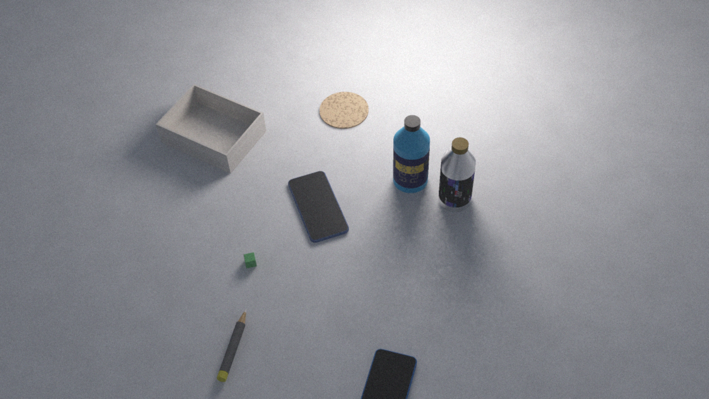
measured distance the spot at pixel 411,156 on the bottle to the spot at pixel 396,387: 0.42 meters
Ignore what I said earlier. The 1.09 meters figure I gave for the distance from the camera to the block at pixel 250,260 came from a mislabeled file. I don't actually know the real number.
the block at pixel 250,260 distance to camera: 1.57 meters
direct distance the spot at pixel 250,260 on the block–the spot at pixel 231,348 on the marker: 0.18 meters
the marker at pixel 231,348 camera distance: 1.46 meters
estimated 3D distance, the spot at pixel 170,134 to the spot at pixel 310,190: 0.31 meters
